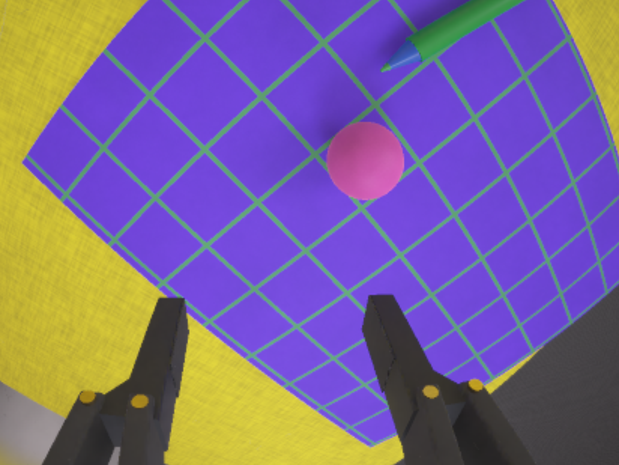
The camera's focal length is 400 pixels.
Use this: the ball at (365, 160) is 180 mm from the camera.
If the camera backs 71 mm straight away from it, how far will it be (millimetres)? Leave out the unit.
251

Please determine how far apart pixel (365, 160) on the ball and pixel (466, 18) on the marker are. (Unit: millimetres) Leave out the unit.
93

